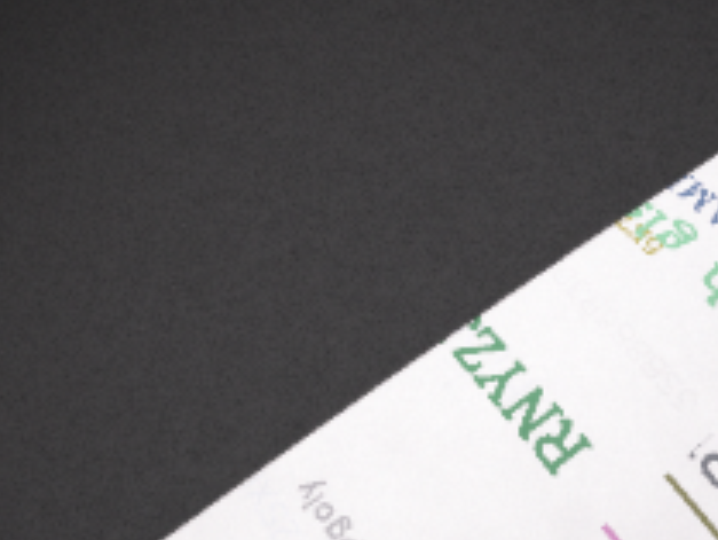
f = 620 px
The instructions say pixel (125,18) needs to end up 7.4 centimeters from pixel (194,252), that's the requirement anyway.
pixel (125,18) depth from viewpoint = 215.1 centimeters
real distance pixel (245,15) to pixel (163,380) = 125 centimeters
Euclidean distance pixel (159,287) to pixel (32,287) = 41.7 centimeters
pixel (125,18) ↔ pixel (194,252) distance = 134.7 centimeters
